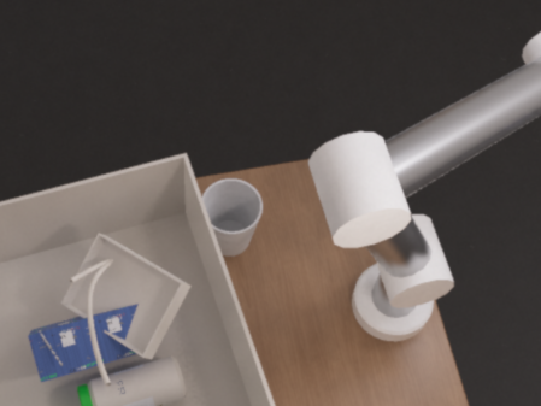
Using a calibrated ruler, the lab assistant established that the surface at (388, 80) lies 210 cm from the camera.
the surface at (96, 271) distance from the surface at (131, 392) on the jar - 14 cm.
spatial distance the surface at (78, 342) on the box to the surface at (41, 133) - 100 cm.
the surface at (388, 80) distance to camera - 210 cm.
